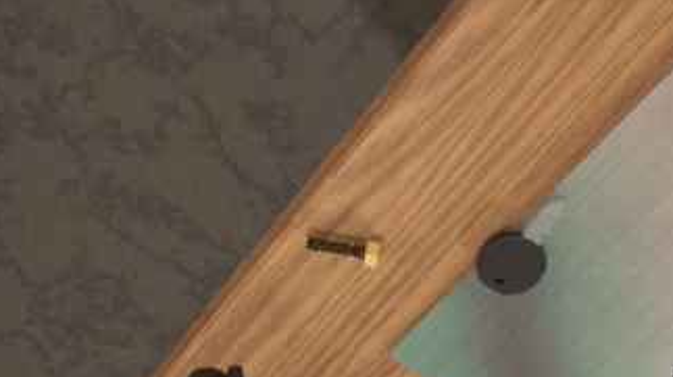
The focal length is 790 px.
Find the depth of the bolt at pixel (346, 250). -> 29.2 centimetres
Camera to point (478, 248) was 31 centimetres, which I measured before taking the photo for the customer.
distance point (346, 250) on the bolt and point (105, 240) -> 114.5 centimetres
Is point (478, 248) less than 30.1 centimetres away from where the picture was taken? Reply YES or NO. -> NO
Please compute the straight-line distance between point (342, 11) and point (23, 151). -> 55.5 centimetres
